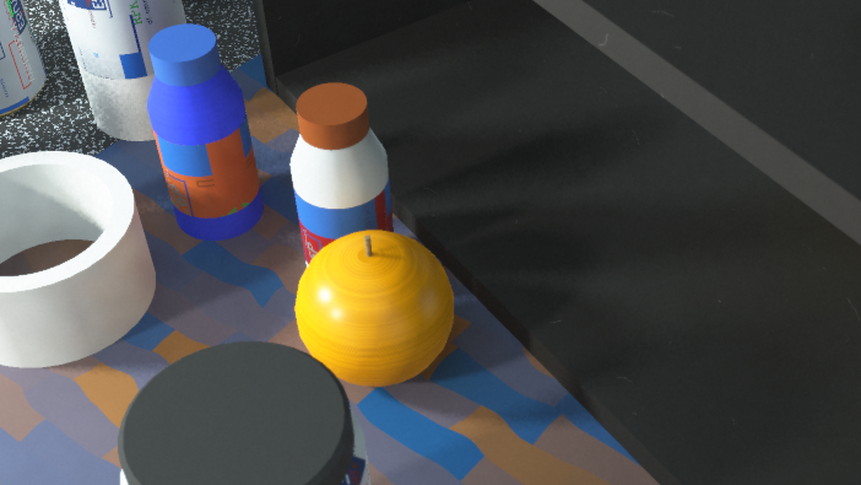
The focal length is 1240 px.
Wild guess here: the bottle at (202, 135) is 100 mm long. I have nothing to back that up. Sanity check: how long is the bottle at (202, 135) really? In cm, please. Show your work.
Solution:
Depth ≈ 58.6 cm
Opposite edges: (177, 25), (227, 239)
Span in the image = √((227 − 177)² + (239 − 25)²) = 220 px
Real span = depth × span in the image ÷ focal length = 58.6 × 220 ÷ 1240 = 10.4 cm
